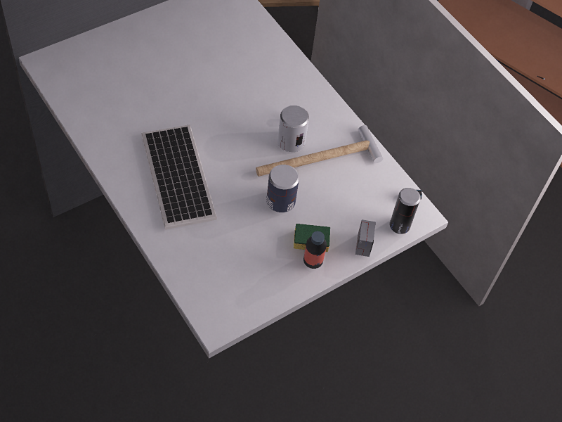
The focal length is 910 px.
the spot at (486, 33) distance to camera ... 3.35 meters
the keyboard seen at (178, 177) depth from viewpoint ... 2.29 meters
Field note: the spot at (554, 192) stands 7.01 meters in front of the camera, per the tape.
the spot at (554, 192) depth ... 7.01 meters
